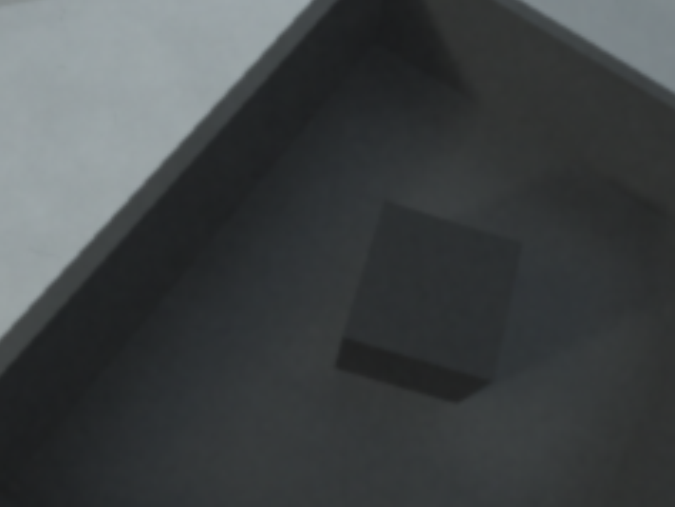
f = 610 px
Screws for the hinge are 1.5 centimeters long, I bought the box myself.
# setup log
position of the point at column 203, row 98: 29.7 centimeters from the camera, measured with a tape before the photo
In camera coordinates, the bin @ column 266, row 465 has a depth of 23.4 centimeters.
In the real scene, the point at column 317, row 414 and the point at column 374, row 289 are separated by 6.5 centimeters, point to point.
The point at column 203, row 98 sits 29.7 centimeters from the camera.
